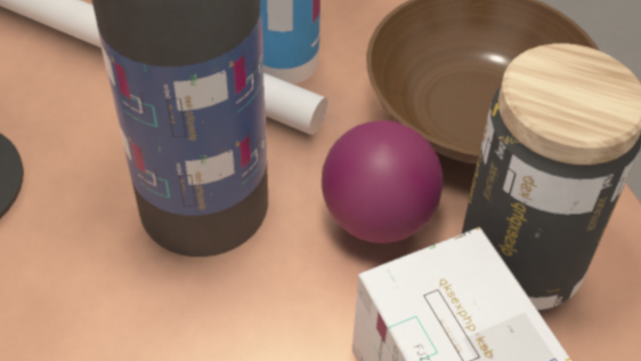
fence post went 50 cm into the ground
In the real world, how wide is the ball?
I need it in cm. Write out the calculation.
Depth ≈ 47.2 cm
Opposite edges: (327, 154), (436, 209)
Apparent size = √((436 − 327)² + (209 − 154)²) = 122 px
Focal length ≈ 890 px
Physical size = depth × apparent size ÷ focal length = 47.2 × 122 ÷ 890 = 6.5 cm
